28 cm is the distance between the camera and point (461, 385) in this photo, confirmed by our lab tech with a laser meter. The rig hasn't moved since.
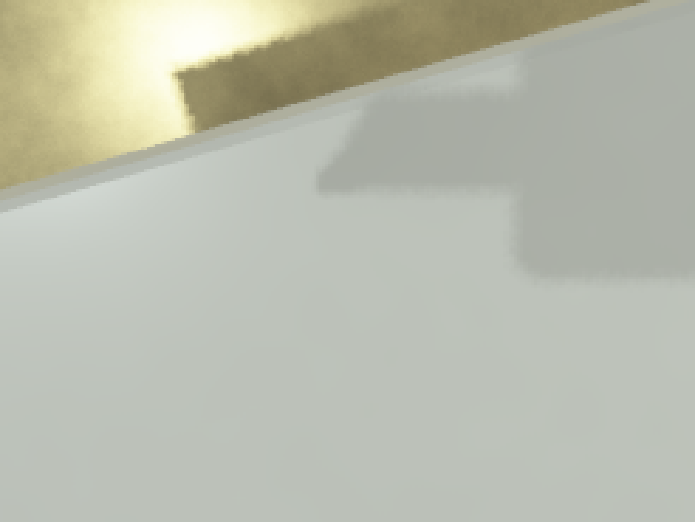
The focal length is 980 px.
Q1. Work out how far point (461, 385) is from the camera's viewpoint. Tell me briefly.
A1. 28 cm from the camera.

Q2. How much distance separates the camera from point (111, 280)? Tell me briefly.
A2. That's 27.7 cm.

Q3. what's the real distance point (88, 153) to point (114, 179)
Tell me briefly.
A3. I get 129.5 cm.

